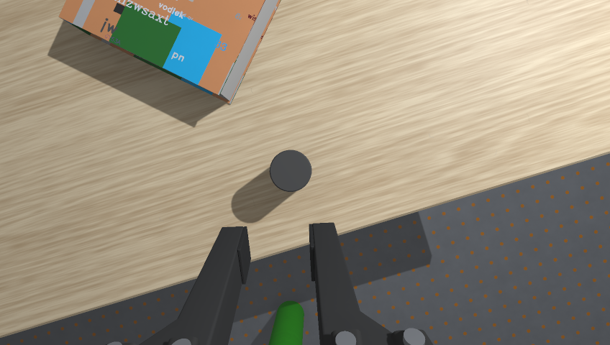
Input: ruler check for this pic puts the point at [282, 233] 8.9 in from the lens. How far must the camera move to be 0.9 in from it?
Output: 8 in
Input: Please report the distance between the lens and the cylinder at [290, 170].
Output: 7.4 in
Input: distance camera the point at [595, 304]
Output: 36.8 in
